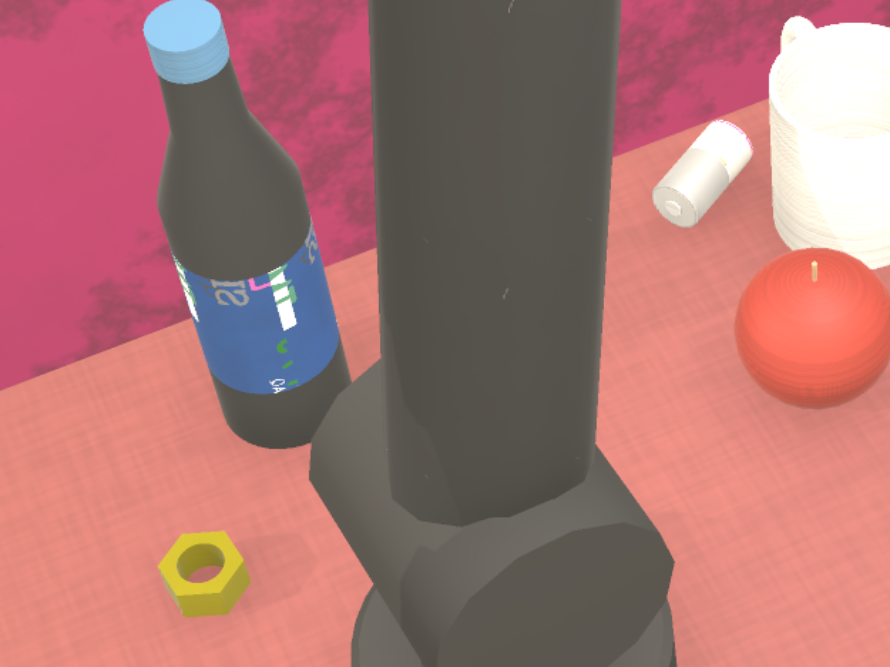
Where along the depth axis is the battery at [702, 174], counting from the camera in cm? 119.1
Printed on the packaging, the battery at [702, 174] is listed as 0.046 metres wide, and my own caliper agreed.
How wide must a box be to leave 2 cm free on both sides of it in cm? 8.6
